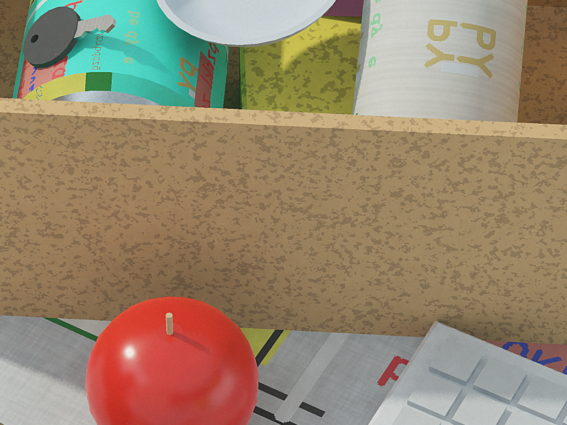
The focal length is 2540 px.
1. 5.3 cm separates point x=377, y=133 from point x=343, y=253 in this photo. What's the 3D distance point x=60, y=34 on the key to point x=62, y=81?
I get 1.6 cm.
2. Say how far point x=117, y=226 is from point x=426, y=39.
It comes to 10.7 cm.
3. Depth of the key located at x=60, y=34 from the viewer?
Depth: 76.9 cm.
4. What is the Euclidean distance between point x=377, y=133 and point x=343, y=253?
Straight line: 5.3 cm.
